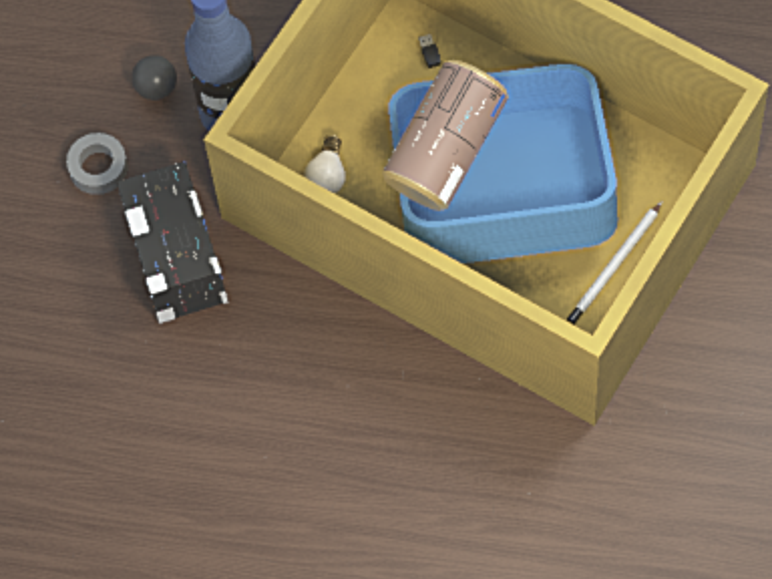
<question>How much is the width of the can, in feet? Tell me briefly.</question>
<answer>0.2 ft wide.</answer>
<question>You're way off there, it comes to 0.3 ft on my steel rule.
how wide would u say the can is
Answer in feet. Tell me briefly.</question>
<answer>0.3 ft</answer>
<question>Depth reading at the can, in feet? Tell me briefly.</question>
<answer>12 ft from the camera.</answer>
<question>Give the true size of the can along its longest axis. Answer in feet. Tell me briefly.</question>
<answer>It's 0.6 ft long.</answer>
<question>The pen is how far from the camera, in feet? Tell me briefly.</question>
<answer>Depth: 12.5 ft.</answer>
